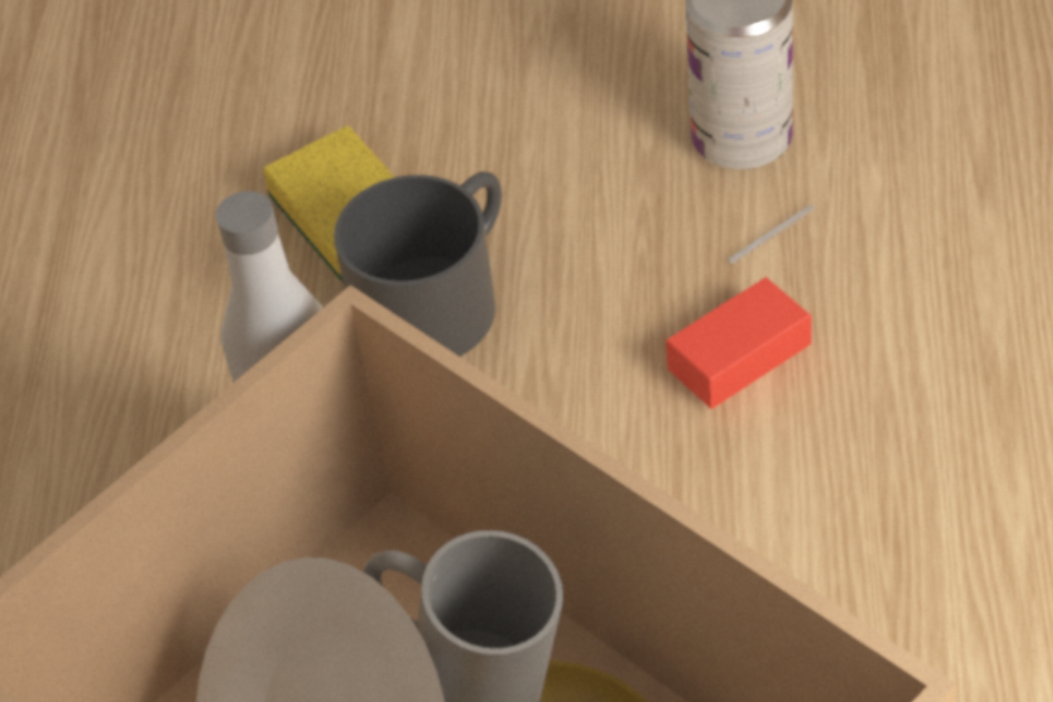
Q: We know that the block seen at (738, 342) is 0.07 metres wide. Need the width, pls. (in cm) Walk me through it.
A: Real size = 7.0 cm (your figure)
No estimate is needed, so the answer is 7.0 cm.
